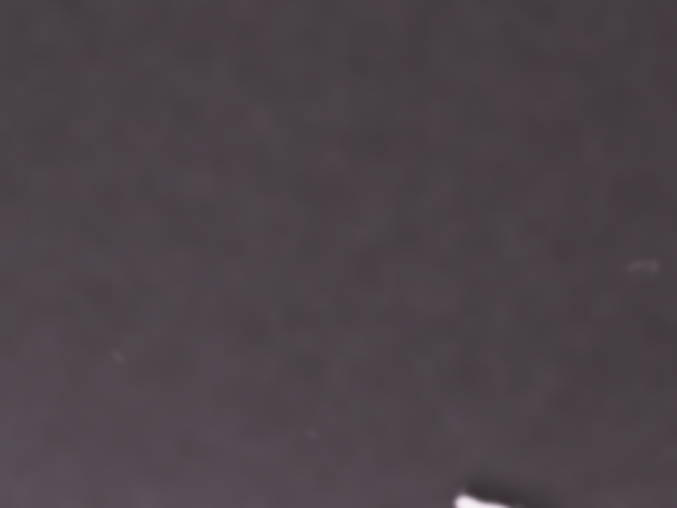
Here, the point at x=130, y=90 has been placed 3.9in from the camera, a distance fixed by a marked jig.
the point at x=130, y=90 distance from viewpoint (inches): 3.9
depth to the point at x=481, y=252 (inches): 4
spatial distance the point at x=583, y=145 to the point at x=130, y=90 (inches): 2
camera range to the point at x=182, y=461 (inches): 6.2
